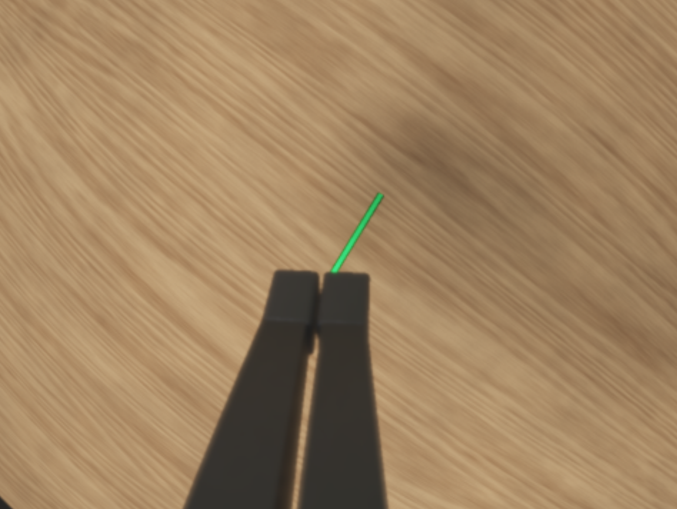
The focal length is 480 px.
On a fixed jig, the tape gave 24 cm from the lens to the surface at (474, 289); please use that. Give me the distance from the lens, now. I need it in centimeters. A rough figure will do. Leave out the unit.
24

